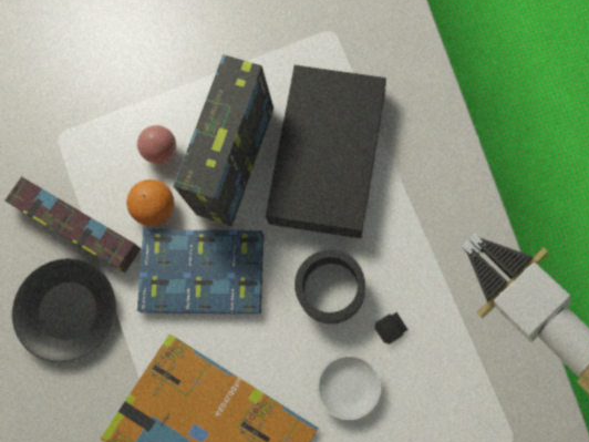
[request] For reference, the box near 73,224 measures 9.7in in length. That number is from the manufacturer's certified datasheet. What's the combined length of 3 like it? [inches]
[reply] 29.1in
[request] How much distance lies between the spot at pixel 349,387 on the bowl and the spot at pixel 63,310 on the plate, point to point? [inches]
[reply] 20.2in
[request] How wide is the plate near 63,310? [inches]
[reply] 6.9in
